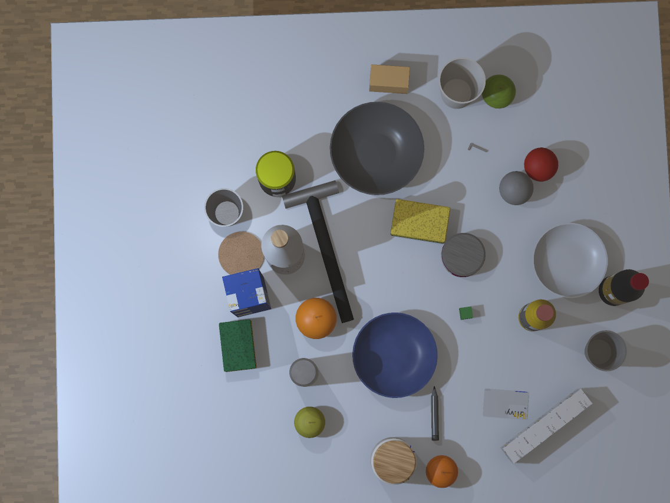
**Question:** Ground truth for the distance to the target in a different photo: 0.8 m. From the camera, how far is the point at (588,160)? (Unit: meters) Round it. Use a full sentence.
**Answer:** Seen from the camera, the point at (588,160) lies at a depth of 2.7 m.

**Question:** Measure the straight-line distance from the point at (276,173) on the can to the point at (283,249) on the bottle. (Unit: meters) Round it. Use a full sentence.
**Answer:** The segment joining the point at (276,173) on the can and the point at (283,249) on the bottle has a length of 0.2 m.

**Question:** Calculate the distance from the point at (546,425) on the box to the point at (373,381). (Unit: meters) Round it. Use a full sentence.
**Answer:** As the crow flies, the point at (546,425) on the box to the point at (373,381) is 0.3 m.

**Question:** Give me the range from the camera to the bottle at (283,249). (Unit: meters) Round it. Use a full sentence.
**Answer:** The z-distance from the camera to the bottle at (283,249) is 2.4 m.

